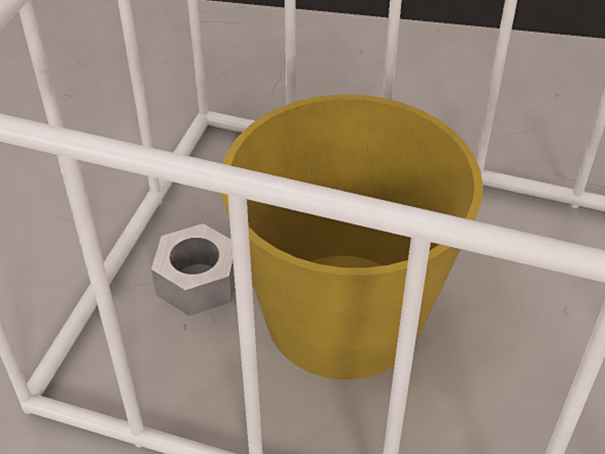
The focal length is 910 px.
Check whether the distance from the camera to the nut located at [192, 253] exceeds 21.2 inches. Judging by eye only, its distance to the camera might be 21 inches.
no
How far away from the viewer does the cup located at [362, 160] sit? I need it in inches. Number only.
14.2
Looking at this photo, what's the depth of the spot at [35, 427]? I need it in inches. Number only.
13.3
